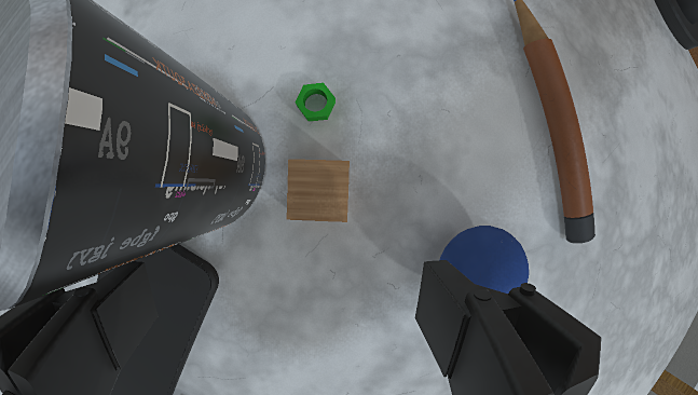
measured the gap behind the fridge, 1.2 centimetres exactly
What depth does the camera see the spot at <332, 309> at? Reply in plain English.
Measured from the camera, the spot at <332, 309> is 15 centimetres away.
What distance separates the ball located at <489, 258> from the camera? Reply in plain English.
The camera sees the ball located at <489, 258> at a depth of 11 centimetres.
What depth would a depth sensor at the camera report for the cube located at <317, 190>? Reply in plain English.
The depth of the cube located at <317, 190> is 12 centimetres.
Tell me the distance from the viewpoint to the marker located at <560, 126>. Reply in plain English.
Measured from the camera, the marker located at <560, 126> is 13 centimetres away.
